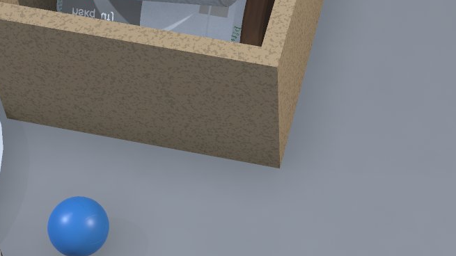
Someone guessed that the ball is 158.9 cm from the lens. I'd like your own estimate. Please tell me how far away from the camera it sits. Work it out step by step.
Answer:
True size: about 3.9 cm
Opposite edges: (56, 249), (100, 205)
Size in the image = sqrt((100 - 56)^2 + (249 - 205)^2) = 62 px
Focal length: about 1210 px
Depth = focal length * true size / size in the image = 1210 * 3.9 / 62 = 76.1 cm
